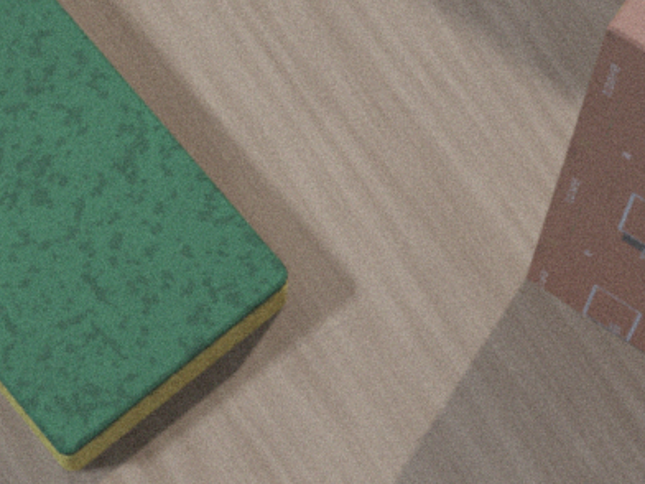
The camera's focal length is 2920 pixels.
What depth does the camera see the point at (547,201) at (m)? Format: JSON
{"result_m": 0.768}

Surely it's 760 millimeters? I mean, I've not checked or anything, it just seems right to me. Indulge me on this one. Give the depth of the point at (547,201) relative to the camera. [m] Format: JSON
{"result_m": 0.768}

